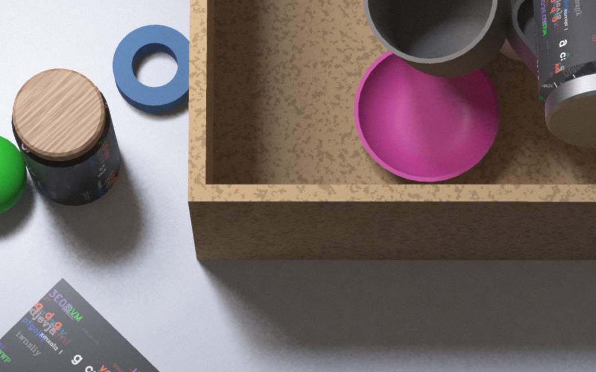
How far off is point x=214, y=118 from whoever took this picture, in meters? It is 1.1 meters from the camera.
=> 1.1
